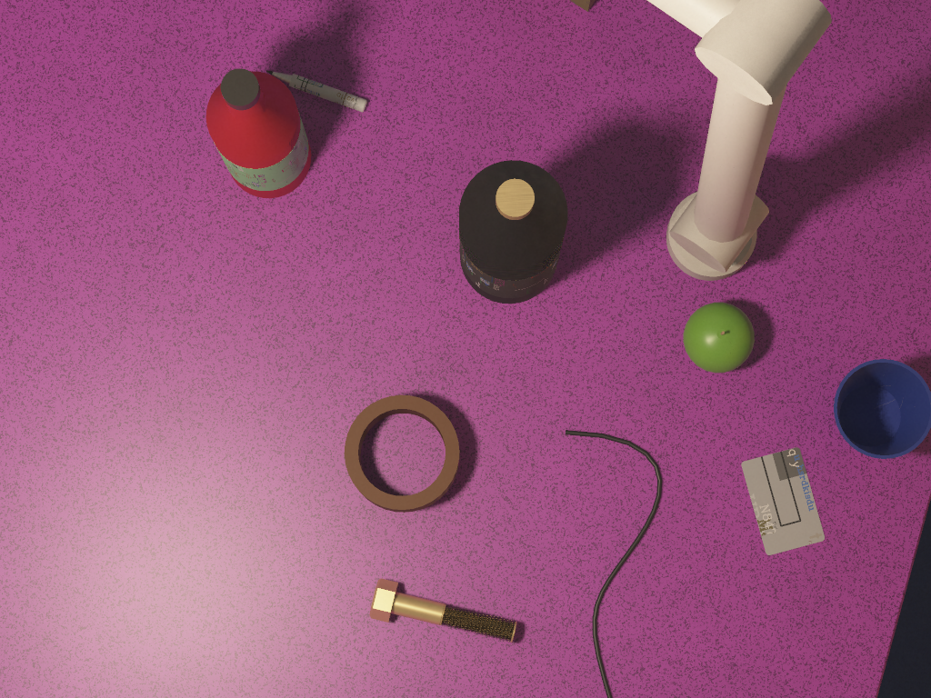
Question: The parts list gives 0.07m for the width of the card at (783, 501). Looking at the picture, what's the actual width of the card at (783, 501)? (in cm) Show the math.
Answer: Physical size ≈ 7.0 cm, as given
So the width is 7.0 cm.
